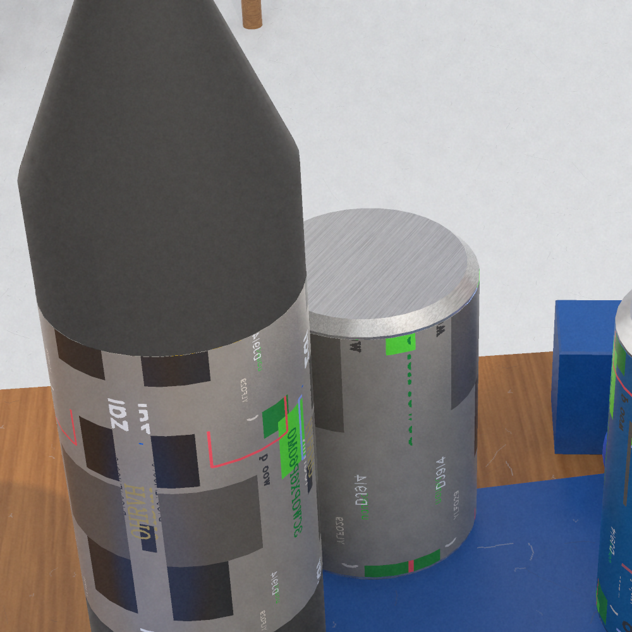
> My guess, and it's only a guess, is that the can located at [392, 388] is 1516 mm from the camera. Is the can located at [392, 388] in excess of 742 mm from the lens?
No
